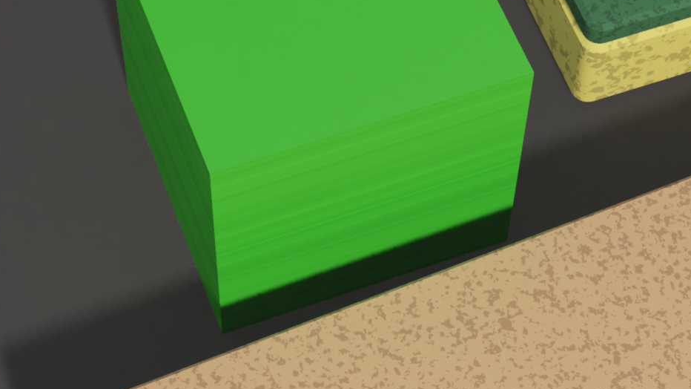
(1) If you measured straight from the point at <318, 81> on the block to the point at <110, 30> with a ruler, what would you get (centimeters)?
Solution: approx. 8.5 cm
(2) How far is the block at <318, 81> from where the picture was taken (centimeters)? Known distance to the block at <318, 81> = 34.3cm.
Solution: 34.3 cm
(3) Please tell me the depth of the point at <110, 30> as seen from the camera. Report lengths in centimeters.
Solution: approx. 41.5 cm
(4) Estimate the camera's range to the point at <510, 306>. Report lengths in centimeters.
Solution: approx. 35.9 cm
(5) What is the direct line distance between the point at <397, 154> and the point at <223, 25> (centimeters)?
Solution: approx. 3.6 cm
